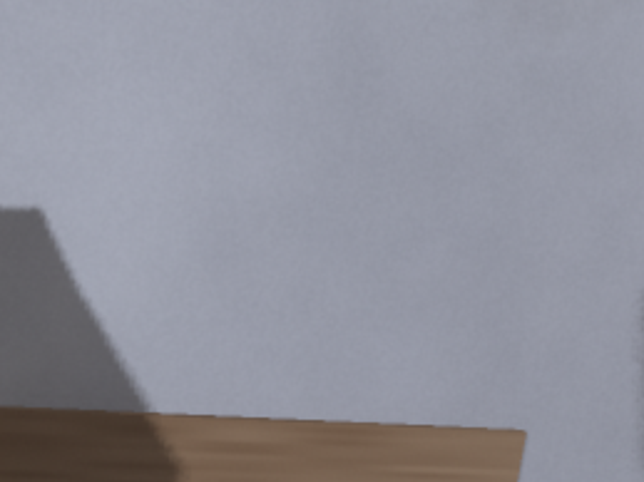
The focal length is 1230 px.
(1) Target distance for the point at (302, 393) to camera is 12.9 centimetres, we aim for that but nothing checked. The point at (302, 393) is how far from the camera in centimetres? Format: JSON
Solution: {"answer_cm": 18.1}
